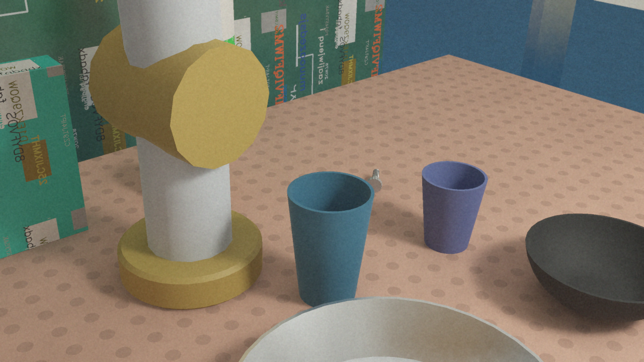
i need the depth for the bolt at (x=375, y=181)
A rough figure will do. 81 centimeters
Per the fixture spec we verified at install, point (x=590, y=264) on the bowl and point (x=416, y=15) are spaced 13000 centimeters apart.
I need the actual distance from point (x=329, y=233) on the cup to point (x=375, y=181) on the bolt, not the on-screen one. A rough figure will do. 25 centimeters
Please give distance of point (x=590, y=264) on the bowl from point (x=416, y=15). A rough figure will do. It looks closer to 392 centimeters, so I'd double-check that 13000 centimeters.
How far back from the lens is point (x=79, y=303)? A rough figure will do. 62 centimeters
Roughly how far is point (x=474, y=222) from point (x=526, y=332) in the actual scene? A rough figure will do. 14 centimeters
